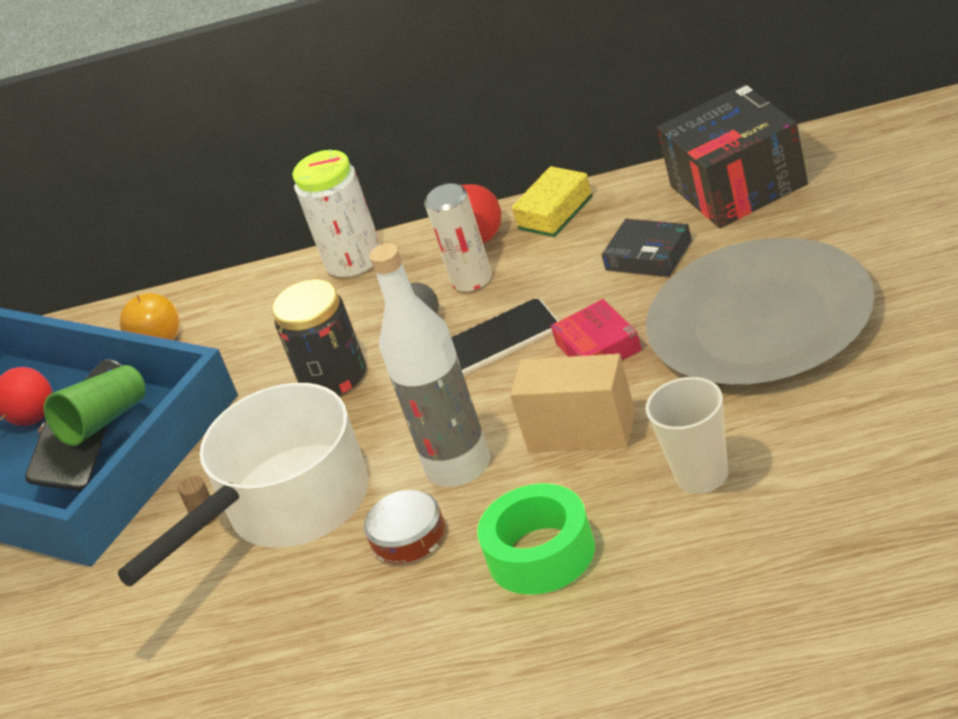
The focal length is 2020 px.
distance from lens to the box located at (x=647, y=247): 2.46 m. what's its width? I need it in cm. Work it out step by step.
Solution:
Distance = 246.0 cm (as stated)
Opposite edges: (609, 243), (684, 251)
Apparent span = sqrt((684 - 609)^2 + (251 - 243)^2) = 75 px
True span = distance * apparent span / focal length = 246.0 * 75 / 2020 = 9.1 cm
